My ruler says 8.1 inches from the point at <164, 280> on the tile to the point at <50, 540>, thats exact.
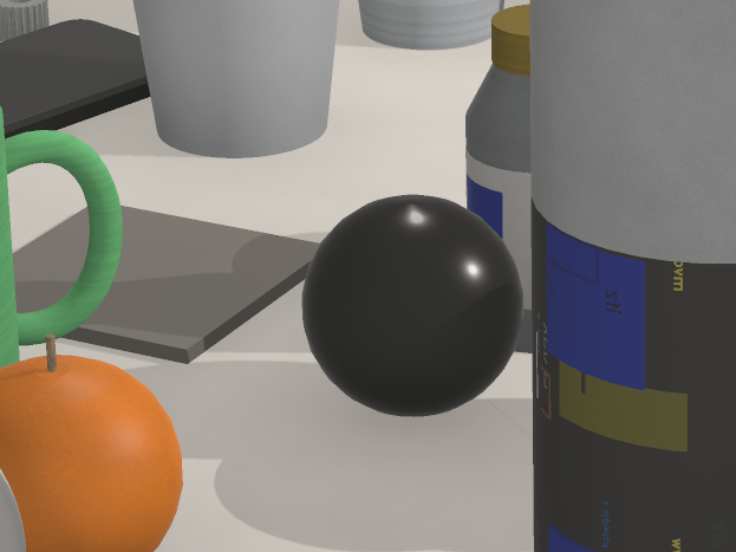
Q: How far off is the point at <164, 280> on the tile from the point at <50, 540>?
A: 8.1 inches.
